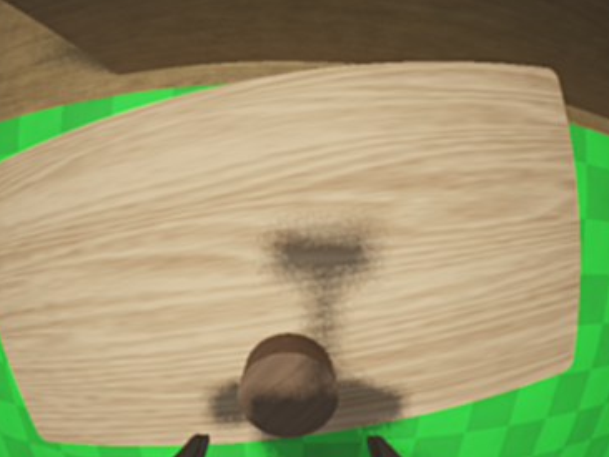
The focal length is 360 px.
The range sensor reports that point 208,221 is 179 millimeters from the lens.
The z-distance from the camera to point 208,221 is 179 millimeters.
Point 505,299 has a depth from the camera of 187 millimeters.
